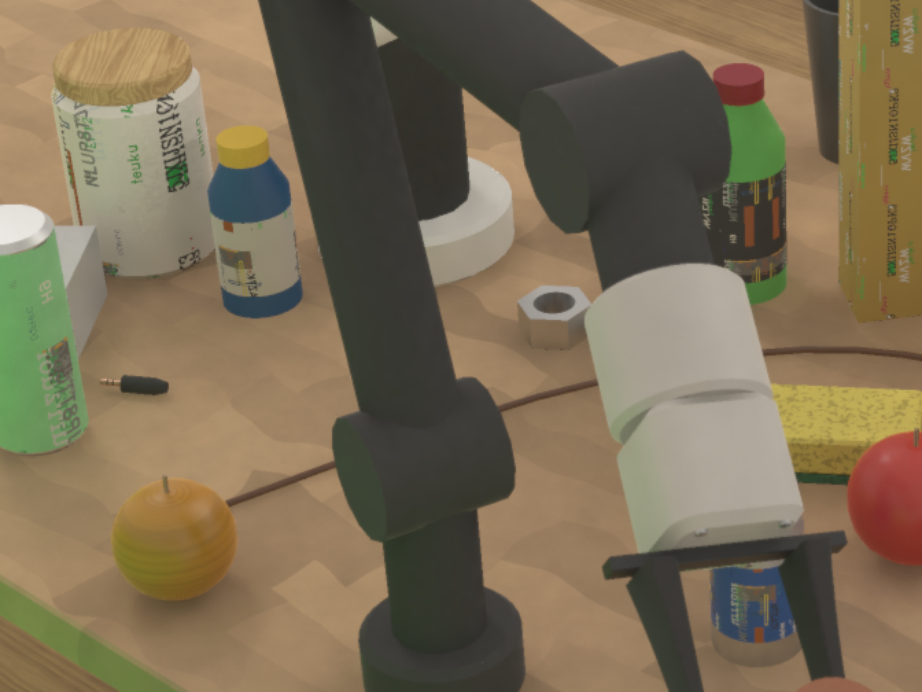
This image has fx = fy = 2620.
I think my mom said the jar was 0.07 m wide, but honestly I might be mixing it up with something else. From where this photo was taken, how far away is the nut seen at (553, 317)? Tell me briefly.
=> Roughly 1.52 m from the viewpoint.
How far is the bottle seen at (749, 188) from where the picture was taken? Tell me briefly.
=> The camera is 1.53 m from the bottle seen at (749, 188).
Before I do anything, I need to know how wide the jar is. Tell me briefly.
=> My estimate is 0.09 m.
